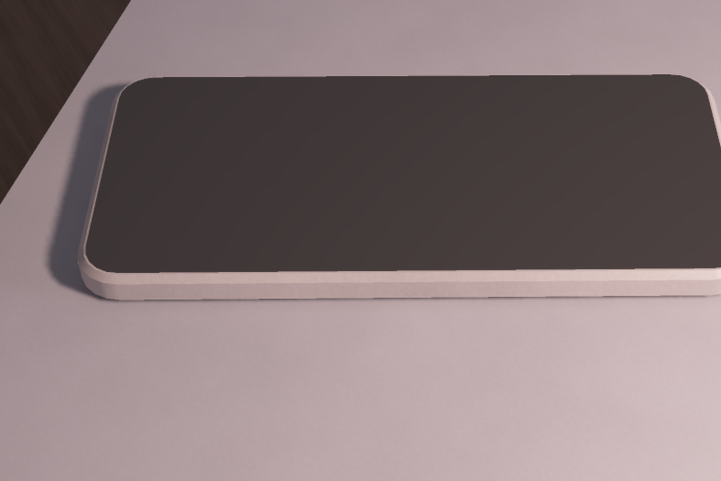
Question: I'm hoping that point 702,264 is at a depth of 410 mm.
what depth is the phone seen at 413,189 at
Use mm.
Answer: About 328 millimetres from the camera.

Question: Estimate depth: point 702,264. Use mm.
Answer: Point 702,264 sits about 308 millimetres away.

